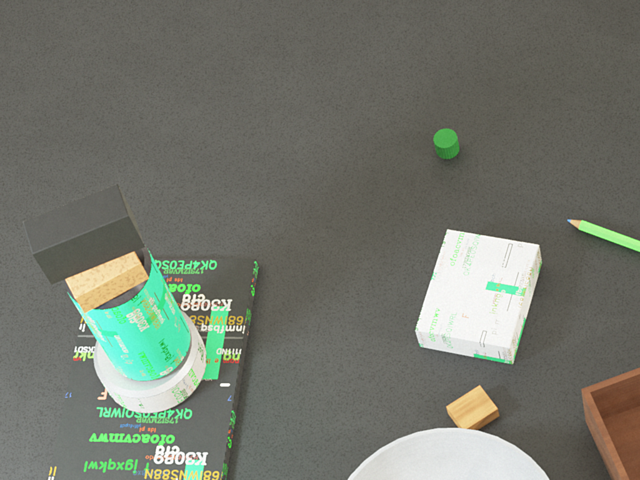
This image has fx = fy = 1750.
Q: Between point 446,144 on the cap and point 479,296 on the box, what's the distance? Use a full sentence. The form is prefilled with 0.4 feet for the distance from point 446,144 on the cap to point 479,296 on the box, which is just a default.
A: Going straight from point 446,144 on the cap to point 479,296 on the box covers 0.5 feet.
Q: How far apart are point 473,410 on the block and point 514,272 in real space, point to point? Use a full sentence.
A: The 3D distance between point 473,410 on the block and point 514,272 comes to 0.4 feet.
